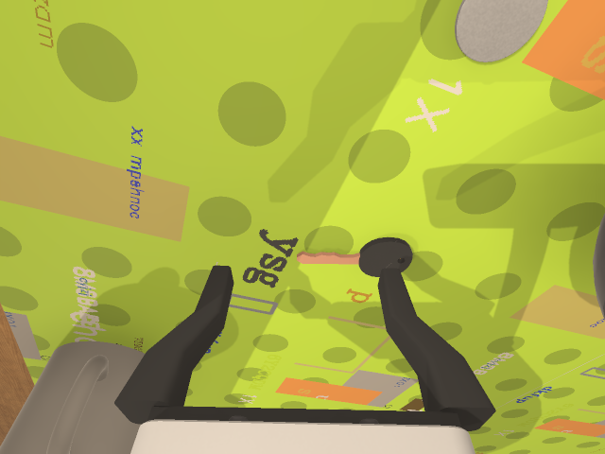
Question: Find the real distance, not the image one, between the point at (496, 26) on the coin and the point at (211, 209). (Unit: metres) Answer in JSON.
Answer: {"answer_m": 0.122}

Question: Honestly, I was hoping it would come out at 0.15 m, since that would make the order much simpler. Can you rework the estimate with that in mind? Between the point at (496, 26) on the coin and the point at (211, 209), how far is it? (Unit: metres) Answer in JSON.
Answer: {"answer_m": 0.122}

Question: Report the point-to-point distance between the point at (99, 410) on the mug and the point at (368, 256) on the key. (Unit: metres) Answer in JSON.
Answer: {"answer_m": 0.184}

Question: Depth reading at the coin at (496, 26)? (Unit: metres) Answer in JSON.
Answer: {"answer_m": 0.101}

